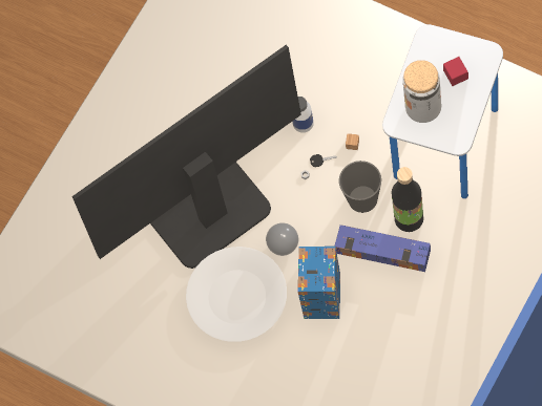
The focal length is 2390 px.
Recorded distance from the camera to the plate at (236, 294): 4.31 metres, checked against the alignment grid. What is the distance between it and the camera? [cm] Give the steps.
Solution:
Distance from the camera ≈ 431.0 cm (as stated)
Answer: 431.0 cm
